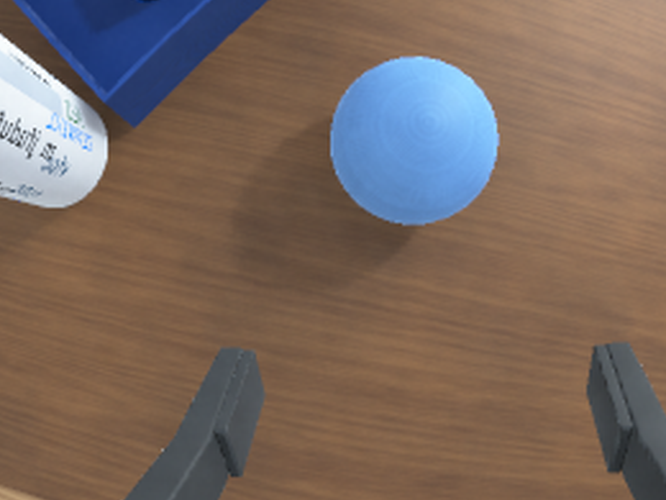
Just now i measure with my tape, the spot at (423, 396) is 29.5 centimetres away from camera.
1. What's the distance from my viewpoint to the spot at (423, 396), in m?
0.295 m
